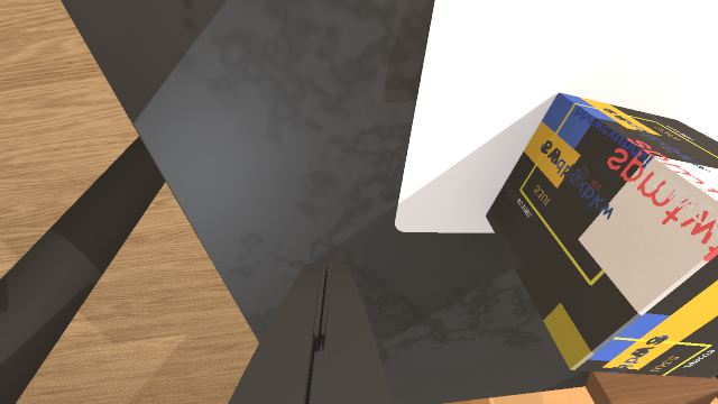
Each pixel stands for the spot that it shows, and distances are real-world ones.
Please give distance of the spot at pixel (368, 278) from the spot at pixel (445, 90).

13 cm

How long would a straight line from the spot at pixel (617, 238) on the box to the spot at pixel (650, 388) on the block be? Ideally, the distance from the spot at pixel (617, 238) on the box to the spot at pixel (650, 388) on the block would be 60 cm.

31 cm

